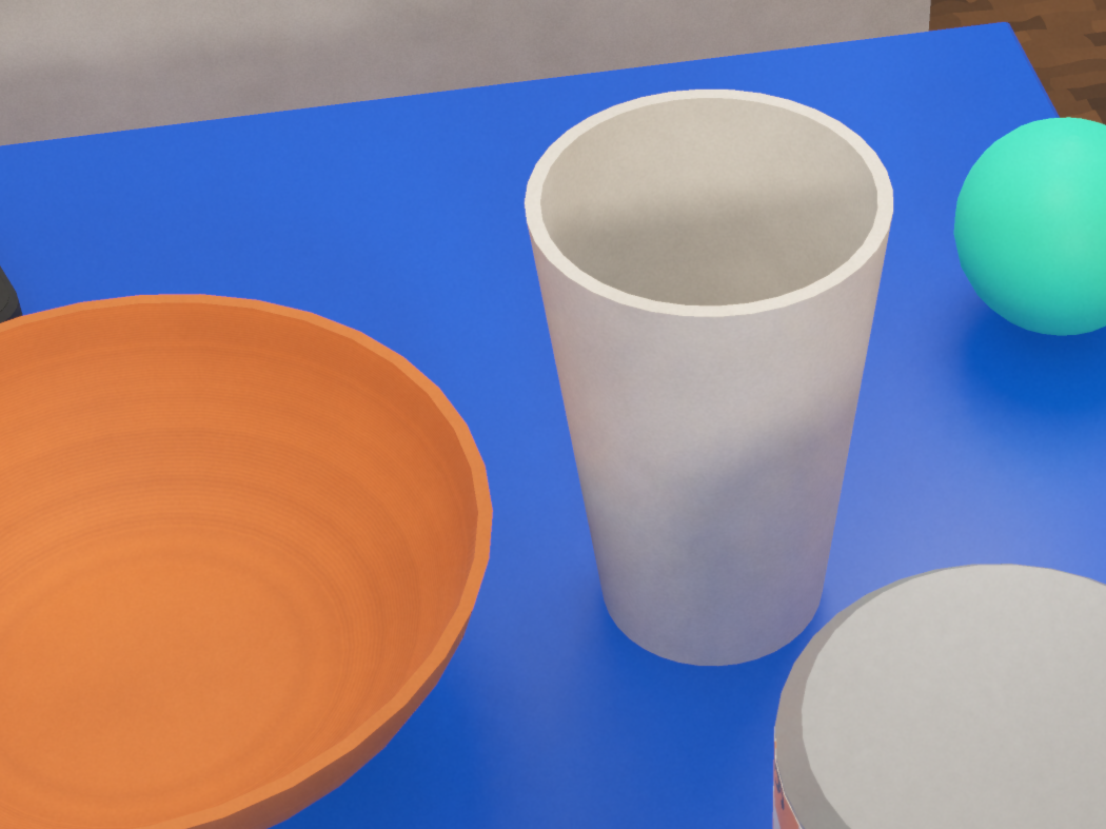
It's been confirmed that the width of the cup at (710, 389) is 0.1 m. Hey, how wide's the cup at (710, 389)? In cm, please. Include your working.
Physical size: about 10.0 cm (from the question)
There's nothing to calculate: the width is 10.0 cm.
